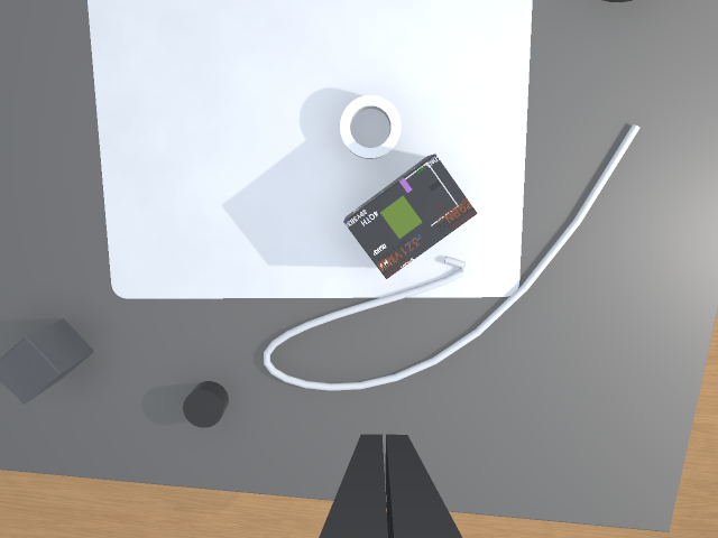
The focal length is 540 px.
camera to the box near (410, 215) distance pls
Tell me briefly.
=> The camera is 40cm from the box near (410, 215).
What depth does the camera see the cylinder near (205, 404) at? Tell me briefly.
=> It's roughly 46cm from the lens.
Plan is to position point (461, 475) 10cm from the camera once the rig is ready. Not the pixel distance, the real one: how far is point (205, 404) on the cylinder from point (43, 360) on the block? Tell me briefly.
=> Roughly 13cm.
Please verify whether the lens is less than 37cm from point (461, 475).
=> no
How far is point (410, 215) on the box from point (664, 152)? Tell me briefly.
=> My estimate is 22cm.
